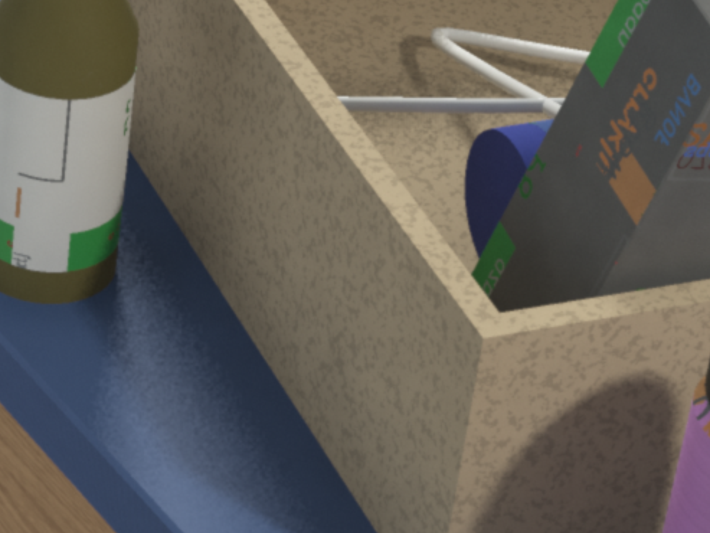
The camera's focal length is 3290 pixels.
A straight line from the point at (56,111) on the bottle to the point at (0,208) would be 5 centimetres long.
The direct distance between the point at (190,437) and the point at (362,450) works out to 7 centimetres.
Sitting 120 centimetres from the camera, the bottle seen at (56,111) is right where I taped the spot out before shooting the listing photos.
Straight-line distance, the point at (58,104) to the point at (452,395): 21 centimetres.
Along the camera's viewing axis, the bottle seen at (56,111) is 120 centimetres out.
